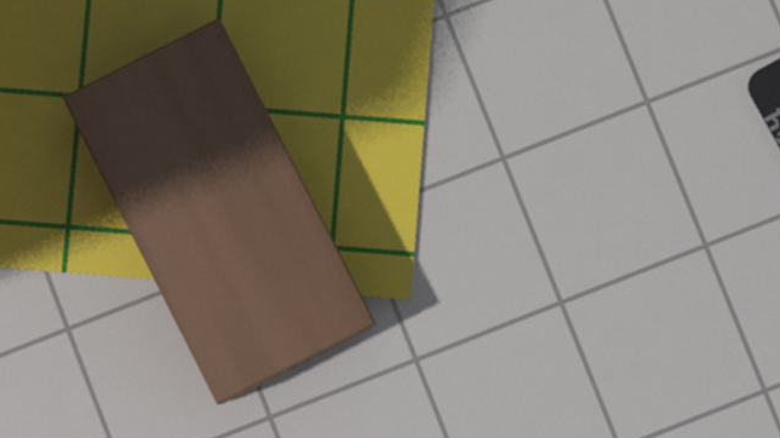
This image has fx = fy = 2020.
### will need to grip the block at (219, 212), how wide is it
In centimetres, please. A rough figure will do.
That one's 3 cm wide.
3 cm

